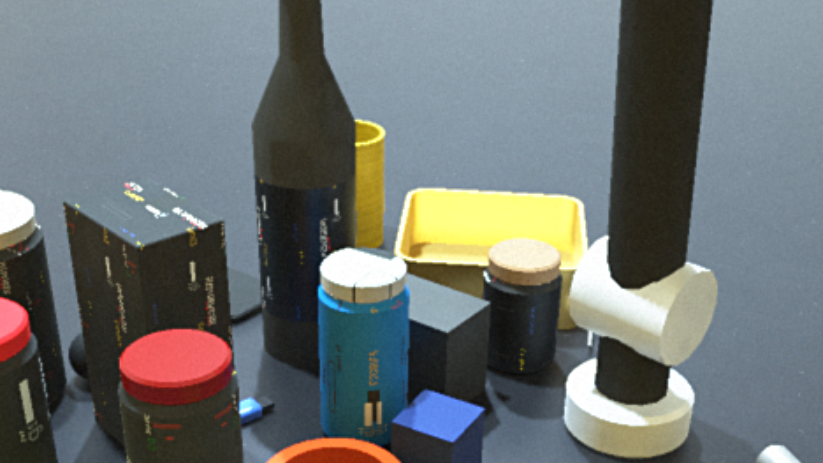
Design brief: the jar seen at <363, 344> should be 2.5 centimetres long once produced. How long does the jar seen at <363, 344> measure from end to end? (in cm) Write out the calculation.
Depth ≈ 78.1 cm
Edge pixels: (364, 249), (364, 440)
Apparent size = 440 - 249 = 191 px
Focal length ≈ 1140 px
Actual size = depth × apparent size / focal length = 78.1 × 191 / 1140 = 13.1 cm
